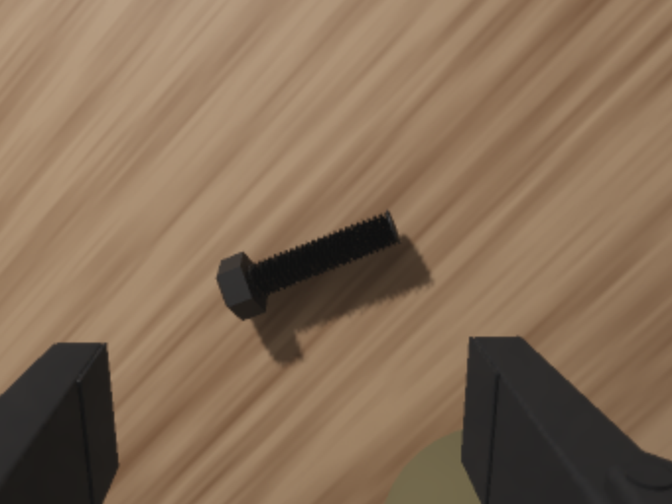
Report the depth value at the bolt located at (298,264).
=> 222 mm
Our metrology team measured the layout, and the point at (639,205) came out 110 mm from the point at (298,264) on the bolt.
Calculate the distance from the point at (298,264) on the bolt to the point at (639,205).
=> 110 mm
